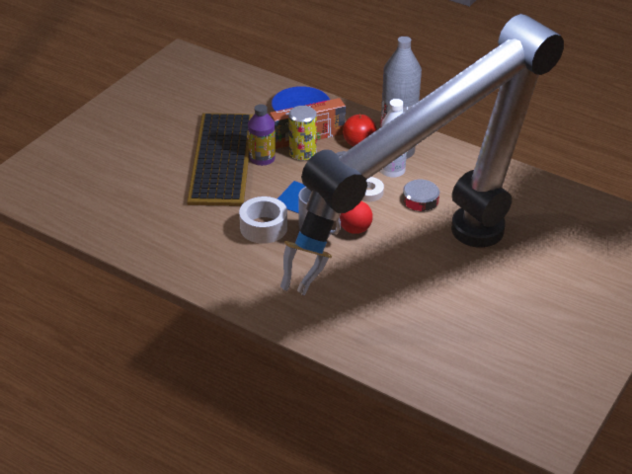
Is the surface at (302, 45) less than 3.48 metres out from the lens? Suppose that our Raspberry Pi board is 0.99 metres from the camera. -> no
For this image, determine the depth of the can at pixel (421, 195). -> ~2.67 metres
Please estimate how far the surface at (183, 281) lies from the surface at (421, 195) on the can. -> ~0.59 metres
